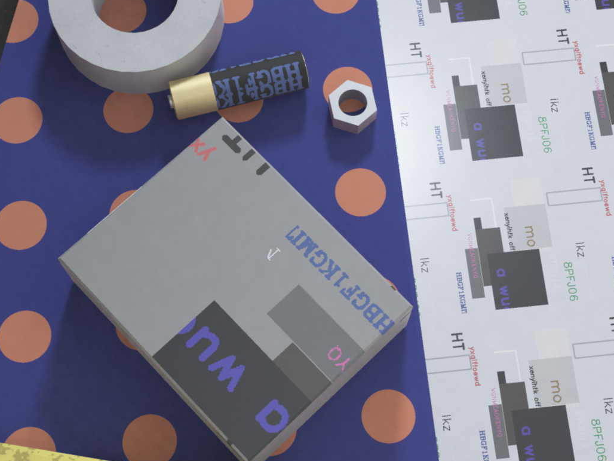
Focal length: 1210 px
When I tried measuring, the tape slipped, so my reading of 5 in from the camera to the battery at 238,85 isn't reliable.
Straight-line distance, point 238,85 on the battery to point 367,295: 4 in.
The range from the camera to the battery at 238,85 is 17 in.
